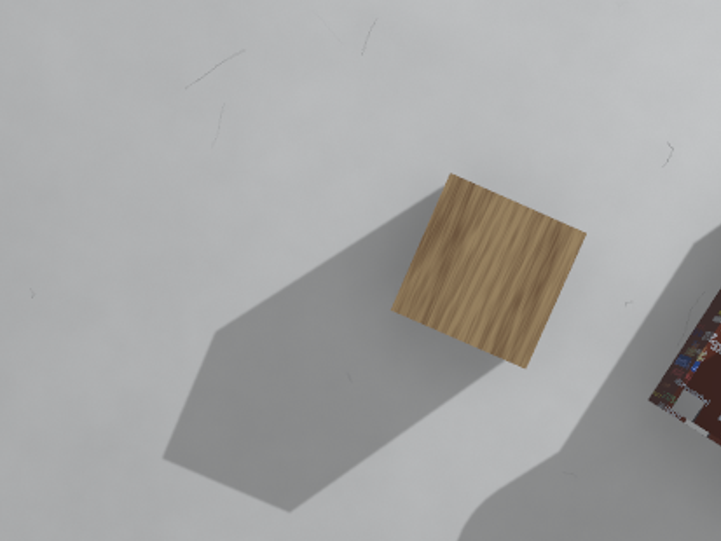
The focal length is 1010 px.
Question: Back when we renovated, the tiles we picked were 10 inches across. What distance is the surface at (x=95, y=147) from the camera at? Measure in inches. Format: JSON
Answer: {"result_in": 18.4}

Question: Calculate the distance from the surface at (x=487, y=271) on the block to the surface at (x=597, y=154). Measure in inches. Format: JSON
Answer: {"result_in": 3.7}

